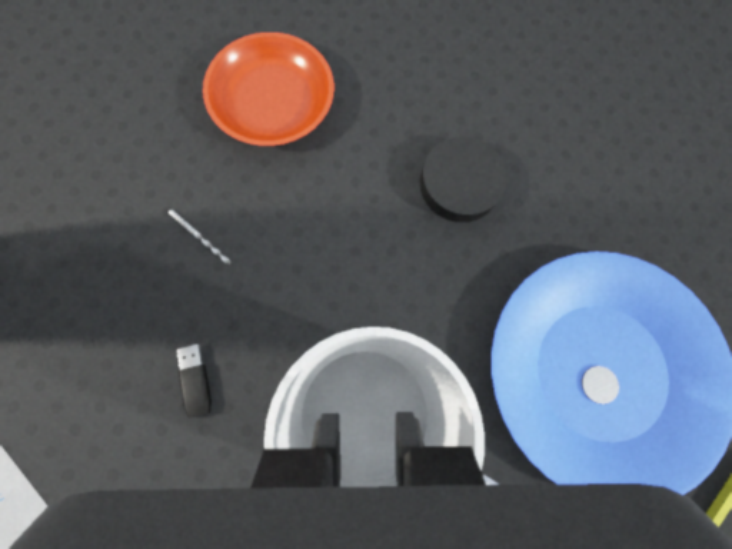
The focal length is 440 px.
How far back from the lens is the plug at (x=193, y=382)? Around 24.6 centimetres
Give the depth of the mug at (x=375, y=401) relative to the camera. Around 25.1 centimetres
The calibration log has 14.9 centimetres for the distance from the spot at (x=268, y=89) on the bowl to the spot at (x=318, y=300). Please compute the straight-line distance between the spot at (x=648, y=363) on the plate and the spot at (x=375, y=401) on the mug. Around 16.6 centimetres
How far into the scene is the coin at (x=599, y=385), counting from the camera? Around 25.6 centimetres
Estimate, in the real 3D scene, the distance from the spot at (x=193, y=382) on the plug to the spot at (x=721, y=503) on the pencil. Around 30.2 centimetres
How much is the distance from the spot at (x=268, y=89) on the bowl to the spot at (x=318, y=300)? 14.9 centimetres
